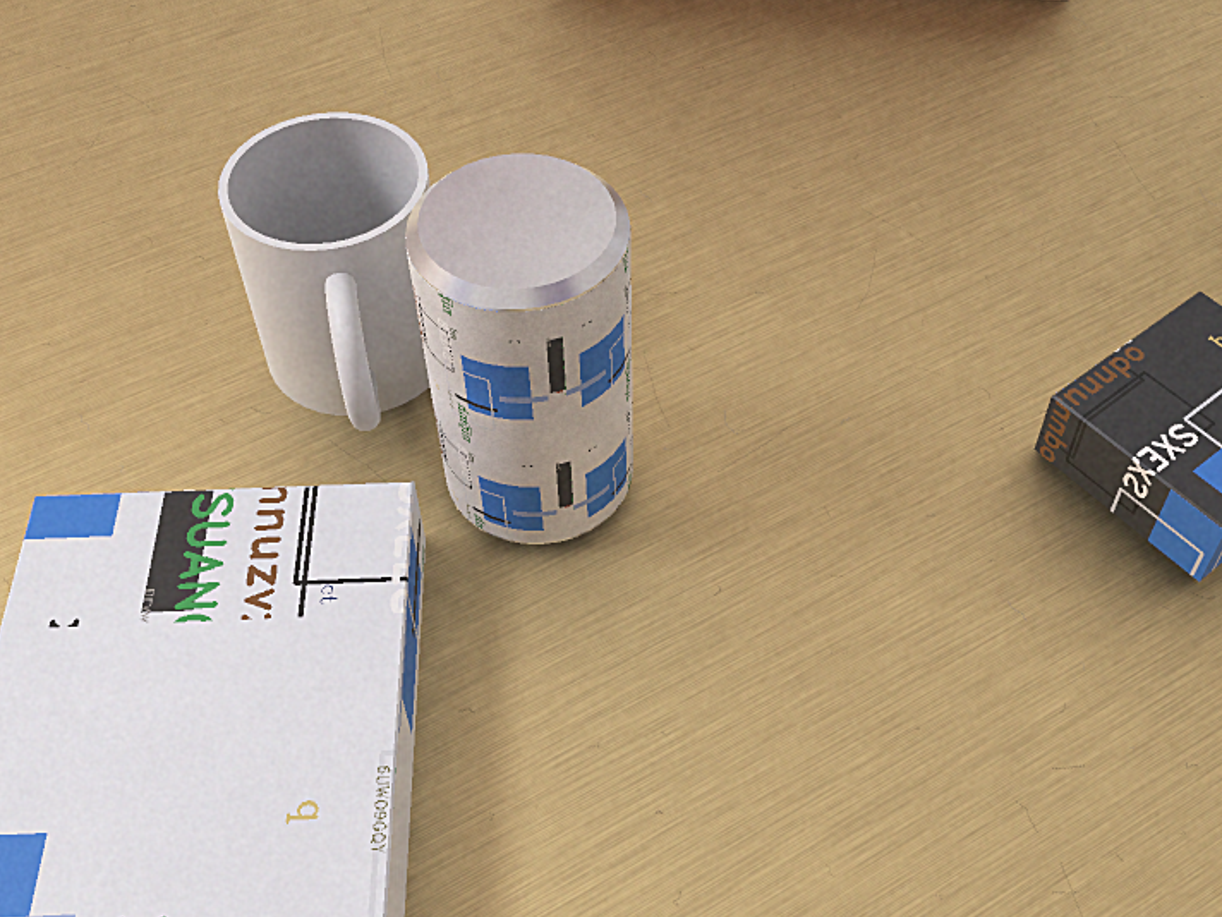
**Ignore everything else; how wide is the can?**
Looks like 2.5in.

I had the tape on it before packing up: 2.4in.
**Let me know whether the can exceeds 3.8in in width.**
no

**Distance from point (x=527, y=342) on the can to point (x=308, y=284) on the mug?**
4in

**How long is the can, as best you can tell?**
5in end to end.

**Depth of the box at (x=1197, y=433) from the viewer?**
Depth: 19.2in.

